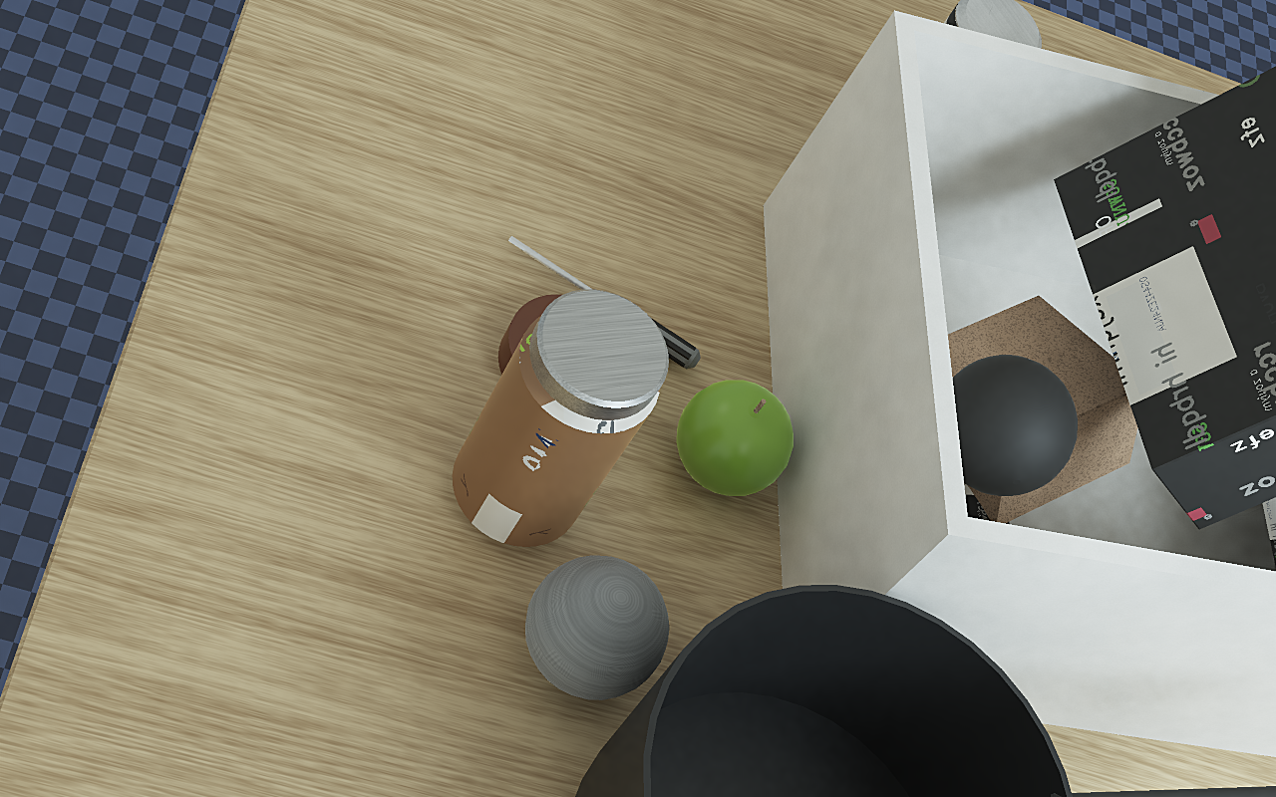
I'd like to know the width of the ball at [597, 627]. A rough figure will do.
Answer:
approx. 0.06 m
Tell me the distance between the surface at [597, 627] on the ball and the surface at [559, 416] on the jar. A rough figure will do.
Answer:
approx. 0.1 m
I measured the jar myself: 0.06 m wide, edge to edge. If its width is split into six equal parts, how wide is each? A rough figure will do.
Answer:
0.01 m
